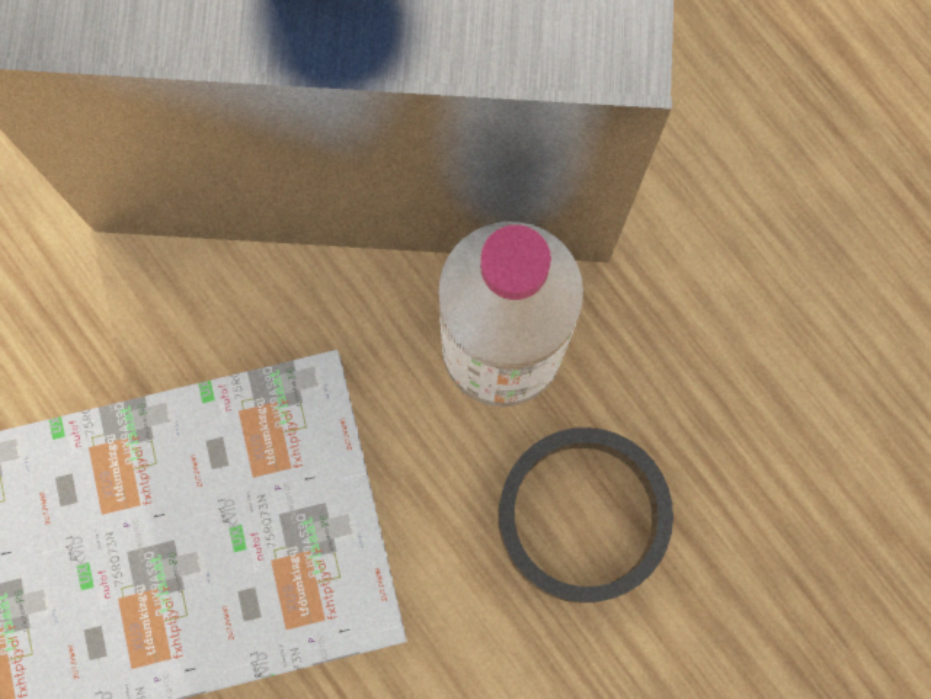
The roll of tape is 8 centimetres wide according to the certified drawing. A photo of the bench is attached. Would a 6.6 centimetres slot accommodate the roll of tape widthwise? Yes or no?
No

